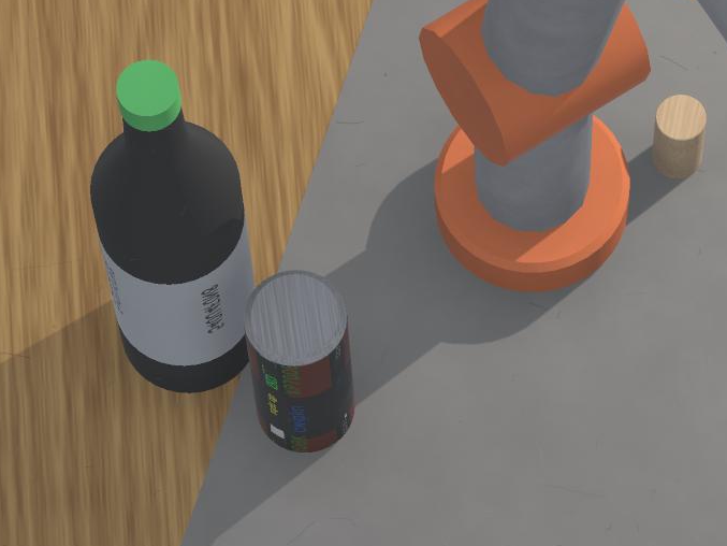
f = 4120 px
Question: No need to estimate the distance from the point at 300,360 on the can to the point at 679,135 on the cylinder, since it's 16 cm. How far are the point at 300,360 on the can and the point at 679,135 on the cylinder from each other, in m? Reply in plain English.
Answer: I get 0.16 m.

